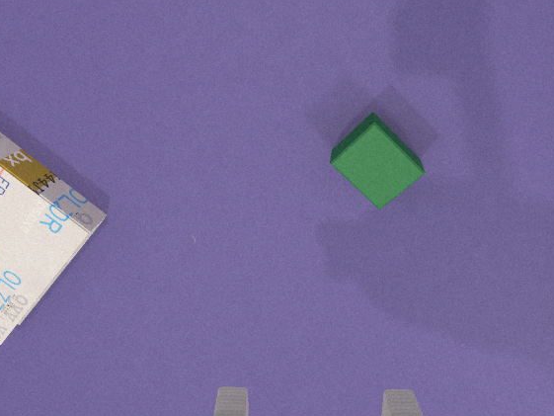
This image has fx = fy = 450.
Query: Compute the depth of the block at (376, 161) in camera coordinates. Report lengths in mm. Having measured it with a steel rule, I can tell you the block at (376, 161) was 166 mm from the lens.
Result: 166 mm
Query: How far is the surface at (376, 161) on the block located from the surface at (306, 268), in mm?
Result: 68 mm
